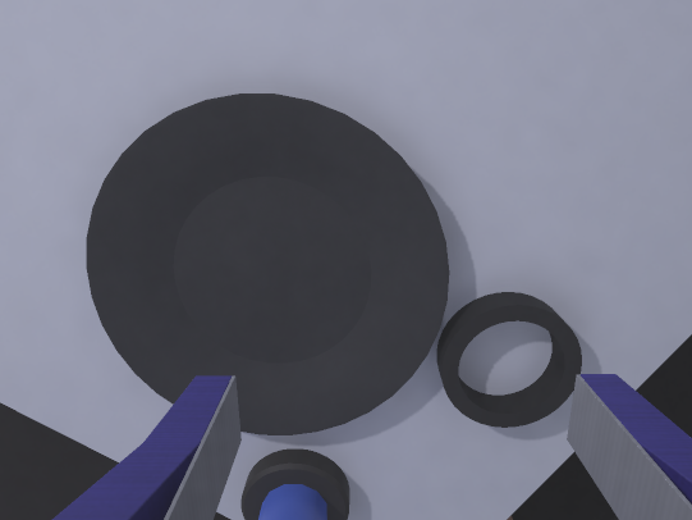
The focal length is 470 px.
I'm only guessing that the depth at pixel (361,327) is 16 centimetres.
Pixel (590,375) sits 9.8 centimetres from the camera.
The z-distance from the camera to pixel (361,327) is 35.1 centimetres.
